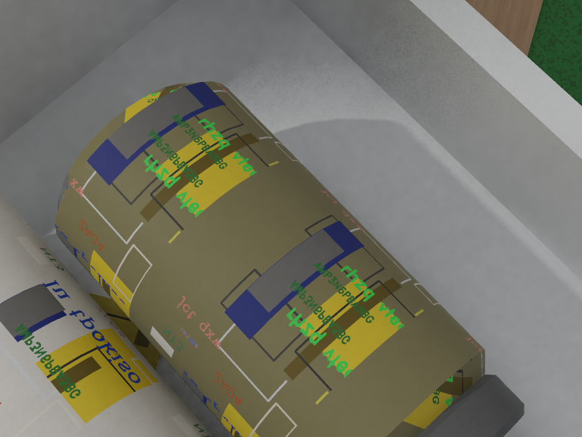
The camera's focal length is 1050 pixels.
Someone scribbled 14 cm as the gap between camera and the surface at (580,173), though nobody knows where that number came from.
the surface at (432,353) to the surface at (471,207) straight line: 9.1 cm.
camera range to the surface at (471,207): 35.4 cm.
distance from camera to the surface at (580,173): 28.8 cm.
